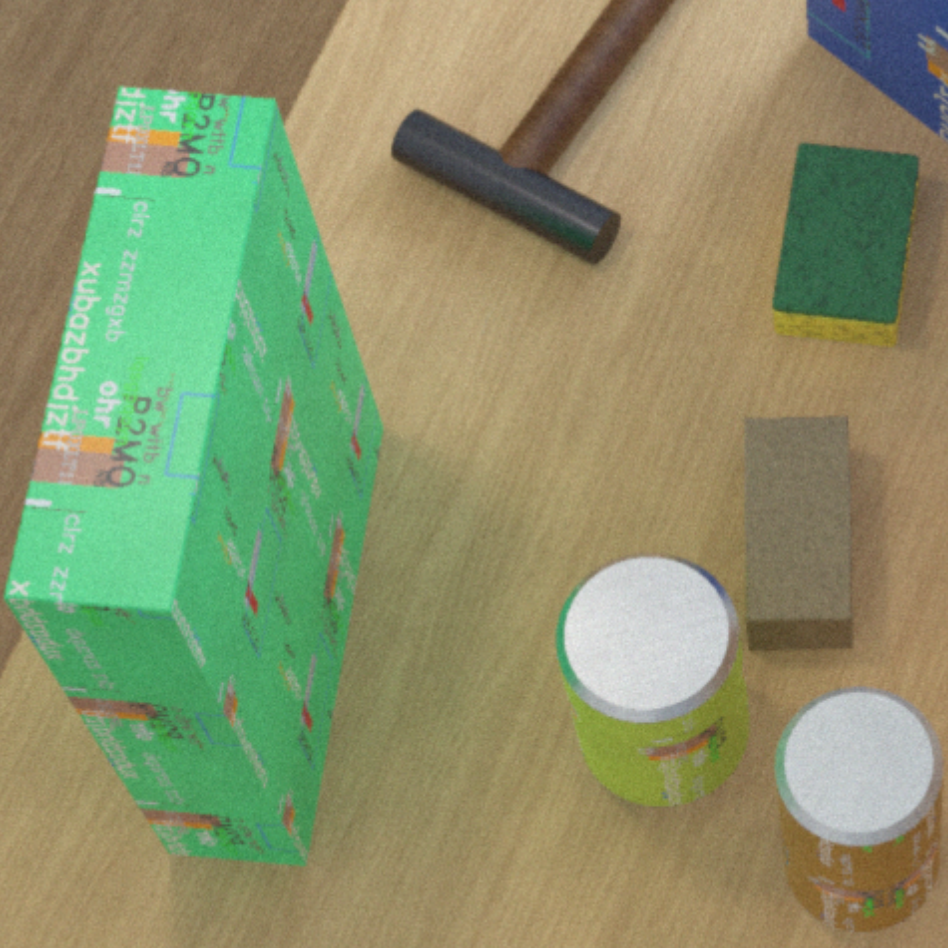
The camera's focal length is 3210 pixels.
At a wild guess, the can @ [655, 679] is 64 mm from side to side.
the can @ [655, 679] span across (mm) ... 71
